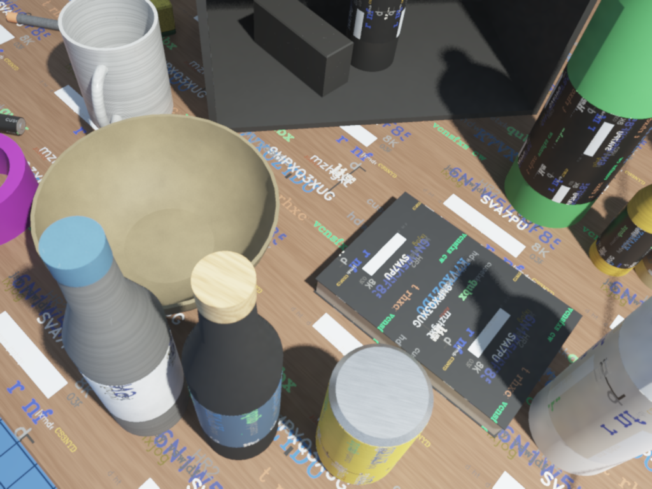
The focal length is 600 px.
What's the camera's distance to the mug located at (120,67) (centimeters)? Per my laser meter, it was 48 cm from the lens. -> 48
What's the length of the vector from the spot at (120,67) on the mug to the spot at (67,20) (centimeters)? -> 6.4
